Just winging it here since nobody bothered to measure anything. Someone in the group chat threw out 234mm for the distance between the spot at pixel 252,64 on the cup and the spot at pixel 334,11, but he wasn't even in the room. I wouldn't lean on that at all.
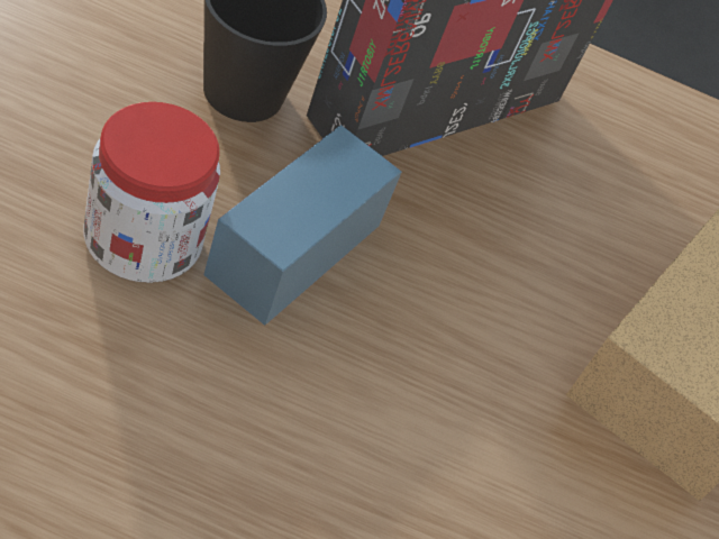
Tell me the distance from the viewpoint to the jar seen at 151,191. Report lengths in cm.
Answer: Depth: 73.5 centimeters.
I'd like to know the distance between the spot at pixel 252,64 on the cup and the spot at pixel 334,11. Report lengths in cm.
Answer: I'd say 17.8 centimeters.
